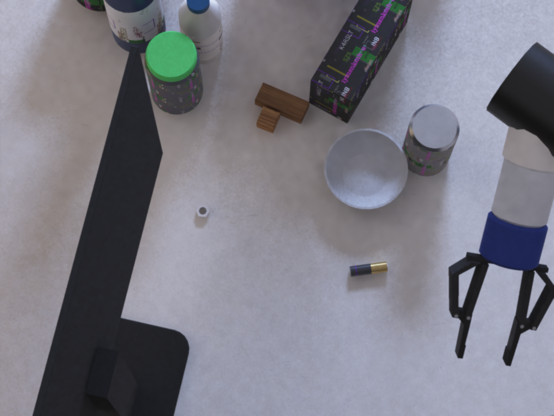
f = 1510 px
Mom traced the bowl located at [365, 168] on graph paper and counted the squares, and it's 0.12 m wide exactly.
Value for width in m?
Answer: 0.12 m
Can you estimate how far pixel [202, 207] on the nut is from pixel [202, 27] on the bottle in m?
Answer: 0.26 m
